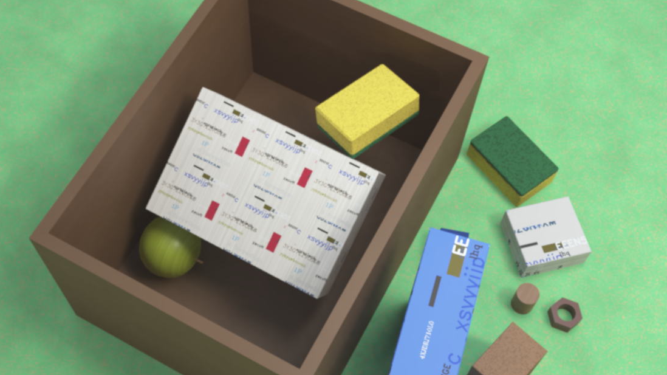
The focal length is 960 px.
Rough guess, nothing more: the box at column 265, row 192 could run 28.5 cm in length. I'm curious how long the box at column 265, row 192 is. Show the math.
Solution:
Depth ≈ 102.5 cm
Edges: (173, 149), (354, 238)
Apparent size = √((354 - 173)² + (238 - 149)²) = 202 px
Physical size = depth · apparent size / focal length = 102.5 · 202 / 960 = 21.6 cm
